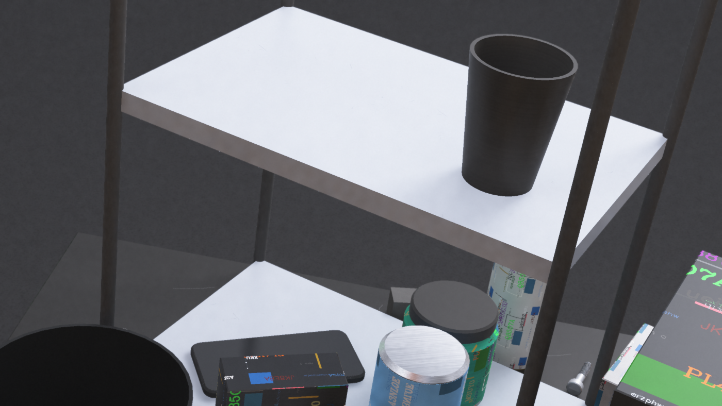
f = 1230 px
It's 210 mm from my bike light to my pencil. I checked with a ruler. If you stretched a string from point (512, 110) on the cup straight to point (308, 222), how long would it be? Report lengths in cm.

approx. 210.7 cm

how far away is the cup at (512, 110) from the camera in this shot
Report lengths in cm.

approx. 82.9 cm

